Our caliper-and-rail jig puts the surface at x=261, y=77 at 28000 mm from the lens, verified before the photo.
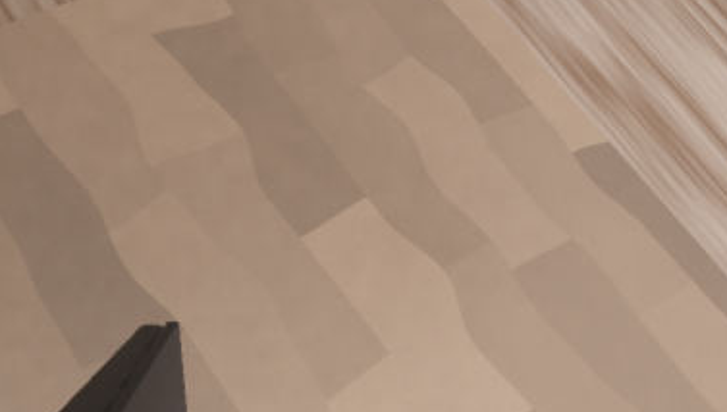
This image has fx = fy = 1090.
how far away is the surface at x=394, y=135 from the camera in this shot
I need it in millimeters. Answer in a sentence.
The camera is 278 mm from the surface at x=394, y=135.
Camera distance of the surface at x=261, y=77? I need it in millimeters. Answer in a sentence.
28000 mm can't be right. It looks like about 278 mm.
